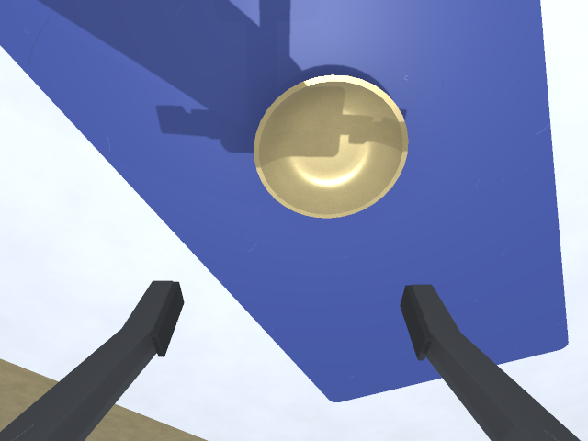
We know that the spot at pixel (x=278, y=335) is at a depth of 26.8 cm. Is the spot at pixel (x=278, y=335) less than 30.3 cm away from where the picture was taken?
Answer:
yes
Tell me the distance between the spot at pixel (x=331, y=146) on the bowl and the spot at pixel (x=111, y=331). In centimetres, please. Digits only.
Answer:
22.9
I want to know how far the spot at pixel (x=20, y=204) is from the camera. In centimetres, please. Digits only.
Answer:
19.8
